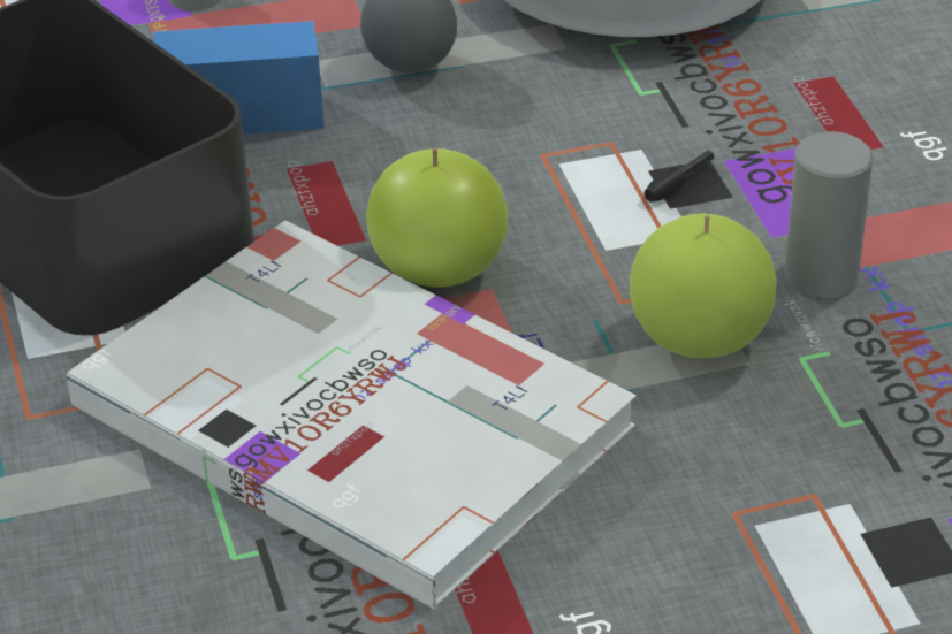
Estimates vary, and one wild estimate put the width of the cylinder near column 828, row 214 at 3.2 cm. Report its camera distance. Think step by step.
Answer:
Physical span ≈ 4.0 cm
Opposite edges: (789, 211), (865, 218)
Span in the image = √((865 − 789)² + (218 − 211)²) = 76 px
Focal length ≈ 2320 px
Distance from the camera = focal length × physical span ÷ span in the image = 2320 × 4.0 ÷ 76 = 122.1 cm
